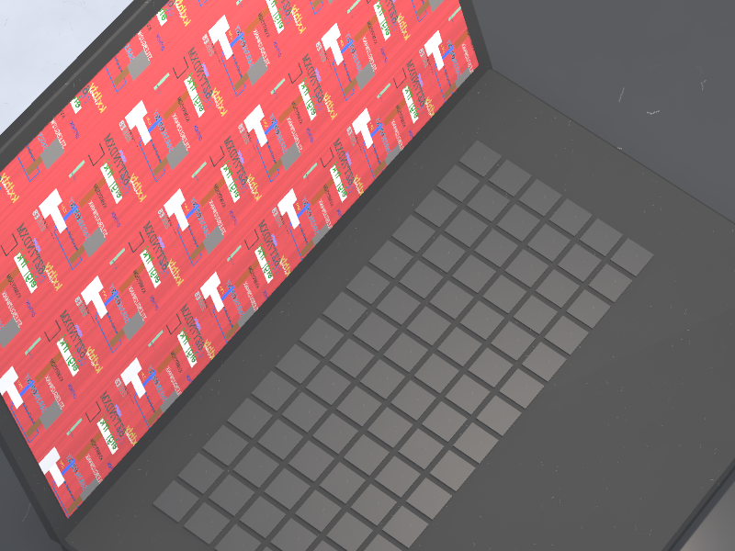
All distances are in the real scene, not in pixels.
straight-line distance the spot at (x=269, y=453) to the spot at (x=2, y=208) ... 0.2 m
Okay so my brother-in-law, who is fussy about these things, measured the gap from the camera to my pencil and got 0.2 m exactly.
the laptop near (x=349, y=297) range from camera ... 1.5 m
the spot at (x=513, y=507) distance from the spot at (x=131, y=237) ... 0.2 m
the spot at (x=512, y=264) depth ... 1.5 m
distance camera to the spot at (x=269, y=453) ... 1.5 m
